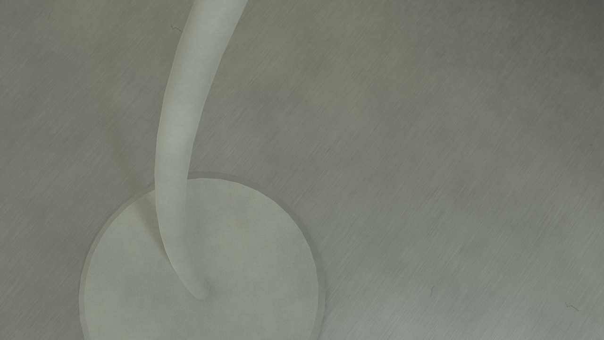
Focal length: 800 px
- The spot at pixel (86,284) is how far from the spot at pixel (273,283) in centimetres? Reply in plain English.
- The 3D distance between the spot at pixel (273,283) and the spot at pixel (86,284) comes to 12.7 centimeters.
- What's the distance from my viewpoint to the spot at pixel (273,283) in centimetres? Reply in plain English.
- The depth of the spot at pixel (273,283) is 54.2 centimeters.
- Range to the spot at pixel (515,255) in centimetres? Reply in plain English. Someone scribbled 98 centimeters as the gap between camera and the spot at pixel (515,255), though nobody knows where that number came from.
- The depth of the spot at pixel (515,255) is 56.6 centimeters.
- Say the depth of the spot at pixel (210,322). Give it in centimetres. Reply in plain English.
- The spot at pixel (210,322) sits 53.5 centimeters from the camera.
